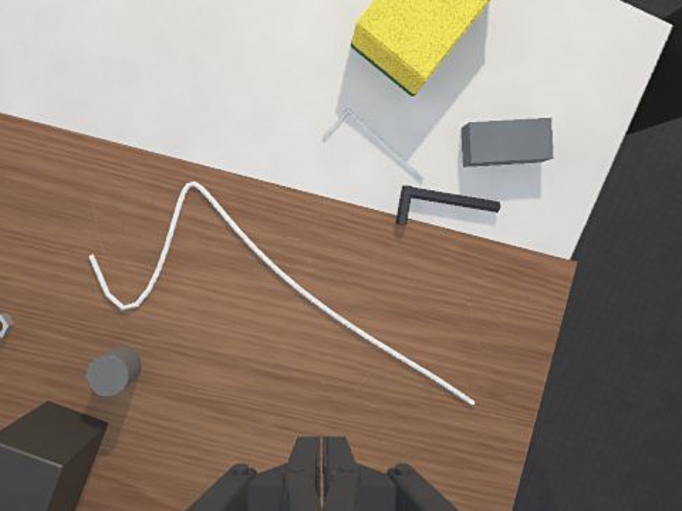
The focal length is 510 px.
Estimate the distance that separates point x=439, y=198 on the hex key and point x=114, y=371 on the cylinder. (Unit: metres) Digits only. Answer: 0.268
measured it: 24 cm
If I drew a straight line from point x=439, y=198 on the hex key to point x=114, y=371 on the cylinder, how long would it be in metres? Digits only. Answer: 0.24
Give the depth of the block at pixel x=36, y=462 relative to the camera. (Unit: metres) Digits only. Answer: 0.268
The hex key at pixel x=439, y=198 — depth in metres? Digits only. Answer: 0.347
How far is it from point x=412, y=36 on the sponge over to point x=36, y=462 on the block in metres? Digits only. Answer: 0.329
